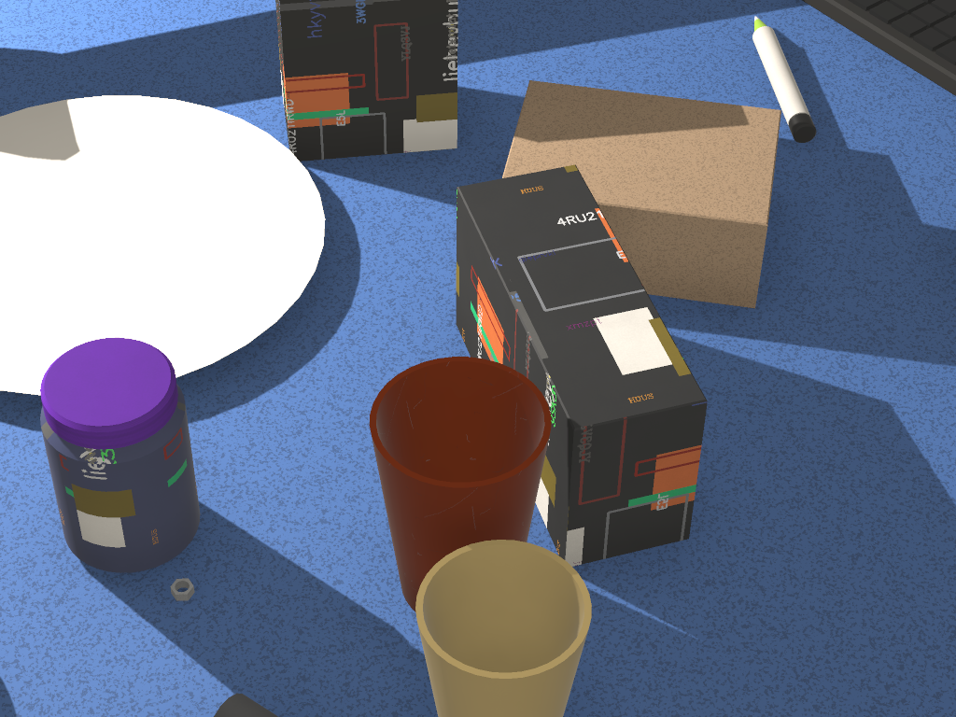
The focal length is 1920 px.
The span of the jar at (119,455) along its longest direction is 11 cm.
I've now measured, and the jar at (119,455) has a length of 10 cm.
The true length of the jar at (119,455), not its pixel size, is 10 cm.
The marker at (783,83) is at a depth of 105 cm.
